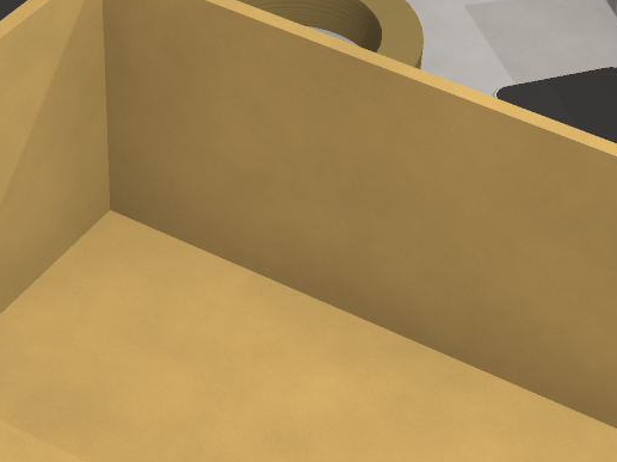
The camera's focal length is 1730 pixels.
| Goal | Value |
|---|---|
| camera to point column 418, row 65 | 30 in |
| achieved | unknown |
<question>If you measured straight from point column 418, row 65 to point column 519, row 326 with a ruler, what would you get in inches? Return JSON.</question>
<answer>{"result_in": 6.9}</answer>
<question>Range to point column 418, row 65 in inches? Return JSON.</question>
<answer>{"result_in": 29.6}</answer>
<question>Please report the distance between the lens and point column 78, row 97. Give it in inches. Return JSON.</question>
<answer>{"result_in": 25.2}</answer>
